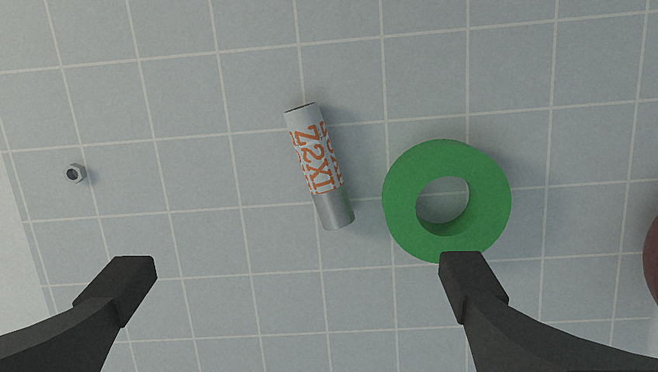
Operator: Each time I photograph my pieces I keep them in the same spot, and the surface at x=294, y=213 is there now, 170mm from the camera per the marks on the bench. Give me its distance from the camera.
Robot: 170mm.
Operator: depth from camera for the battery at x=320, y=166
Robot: 150mm.
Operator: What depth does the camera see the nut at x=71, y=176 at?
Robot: 169mm.
